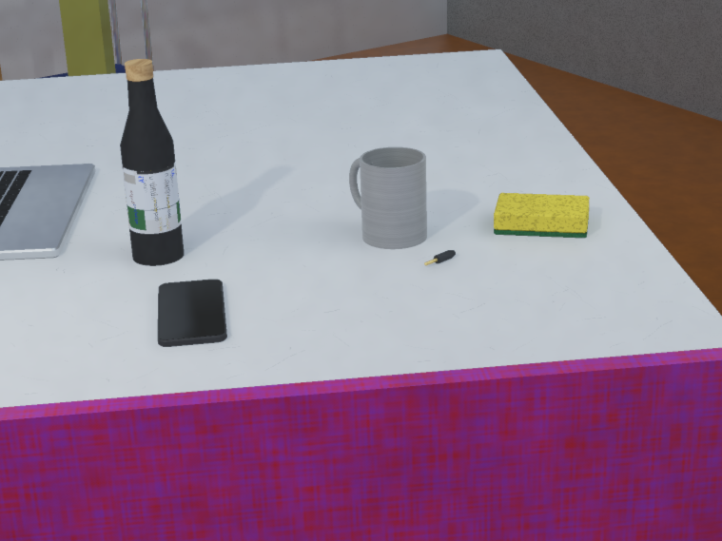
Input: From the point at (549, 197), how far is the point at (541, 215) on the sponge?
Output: 0.06 m
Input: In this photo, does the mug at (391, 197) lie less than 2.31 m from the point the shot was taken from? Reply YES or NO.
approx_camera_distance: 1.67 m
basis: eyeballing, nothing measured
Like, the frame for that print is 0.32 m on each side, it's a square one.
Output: YES
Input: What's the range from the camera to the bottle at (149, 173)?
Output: 1.49 m
